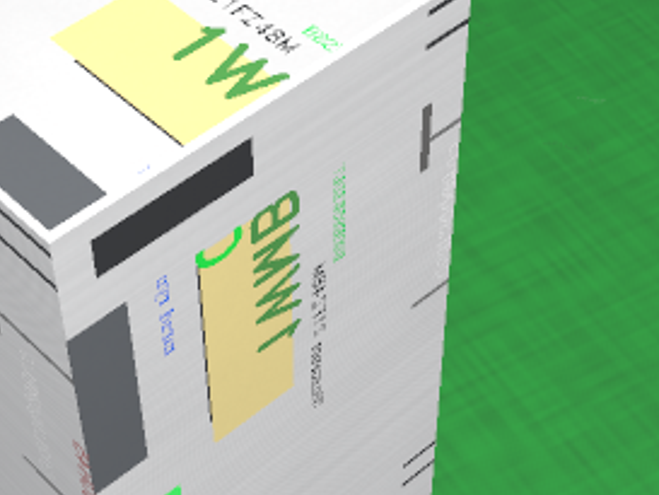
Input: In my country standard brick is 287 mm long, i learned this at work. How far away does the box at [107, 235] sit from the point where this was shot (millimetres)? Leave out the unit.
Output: 199
